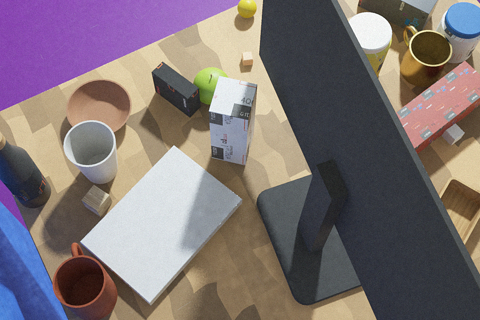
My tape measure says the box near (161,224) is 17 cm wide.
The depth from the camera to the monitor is 86.9 cm.
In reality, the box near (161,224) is 17 cm wide.
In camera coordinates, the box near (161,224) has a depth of 116.8 cm.
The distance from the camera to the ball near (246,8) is 134.2 cm.
